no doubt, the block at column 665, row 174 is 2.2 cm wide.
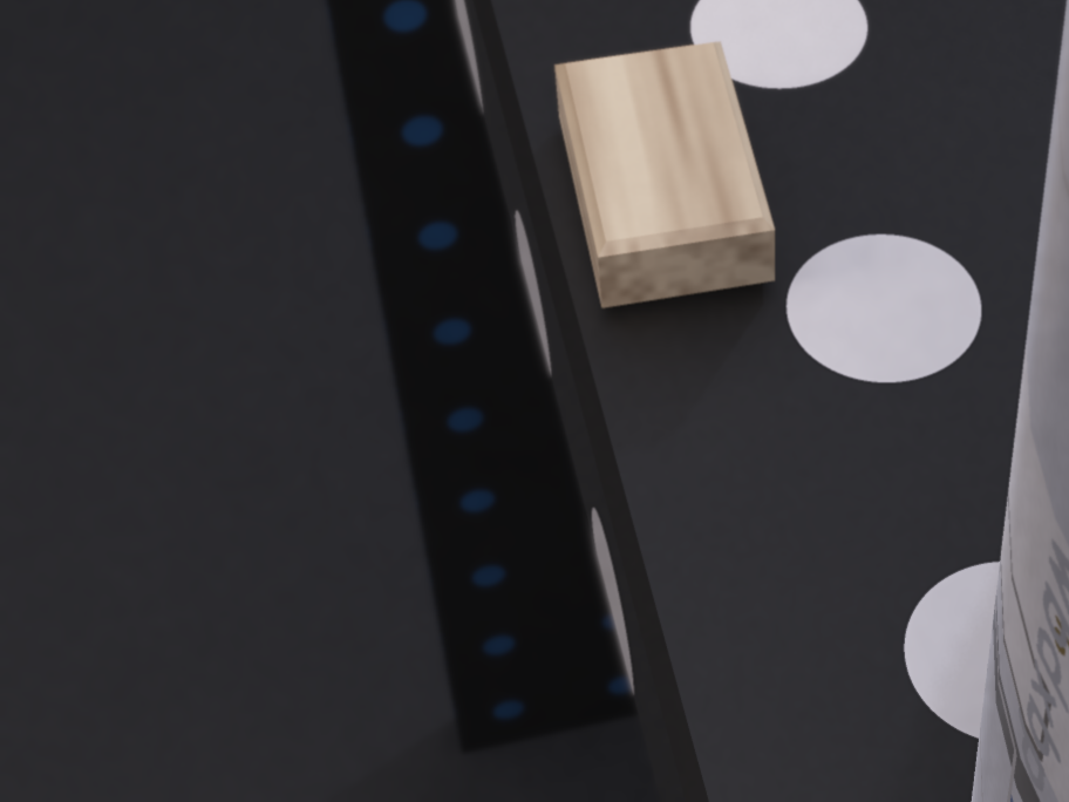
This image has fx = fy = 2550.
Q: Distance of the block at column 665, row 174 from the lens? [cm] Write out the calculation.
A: Physical span = 2.2 cm (given)
Edge pixels: (577, 192), (752, 153)
Apparent span = √((752 - 577)² + (192 - 153)²) = 179 px
Distance = focal length · physical span / apparent span = 2550 · 2.2 / 179 = 31.3 cm
